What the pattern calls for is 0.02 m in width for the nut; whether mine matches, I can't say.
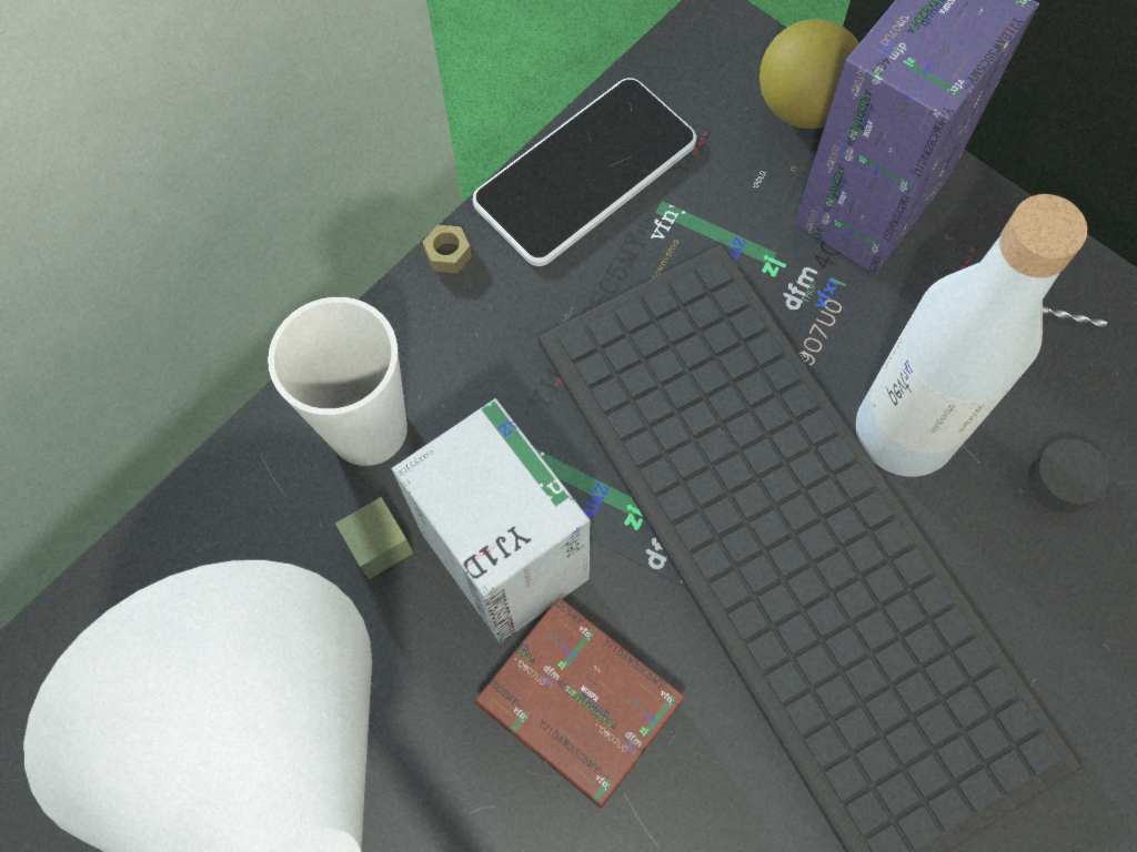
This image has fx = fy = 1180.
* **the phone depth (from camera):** 0.757 m
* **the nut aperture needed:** 0.027 m
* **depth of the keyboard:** 0.656 m
